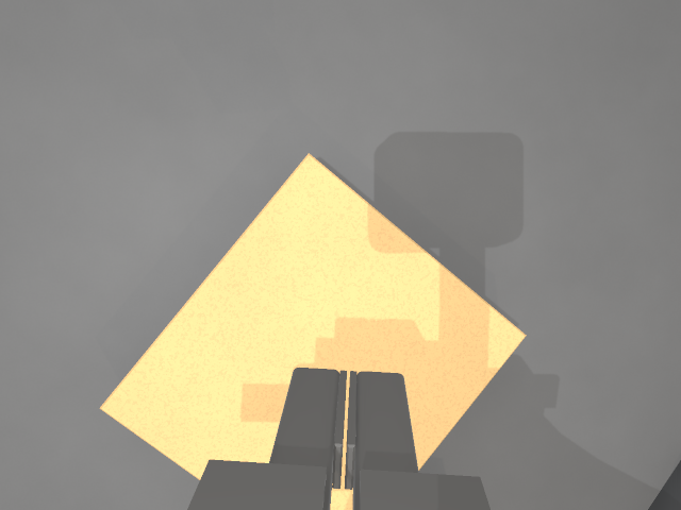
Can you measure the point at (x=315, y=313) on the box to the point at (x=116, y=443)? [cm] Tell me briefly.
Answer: About 12 cm.
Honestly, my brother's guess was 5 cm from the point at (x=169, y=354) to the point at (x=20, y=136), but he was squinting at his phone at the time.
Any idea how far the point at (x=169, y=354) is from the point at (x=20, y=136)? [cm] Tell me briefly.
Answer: Roughly 12.4 cm in a straight line.
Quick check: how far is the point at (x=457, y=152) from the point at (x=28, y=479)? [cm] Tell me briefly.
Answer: They're about 26.3 cm apart.
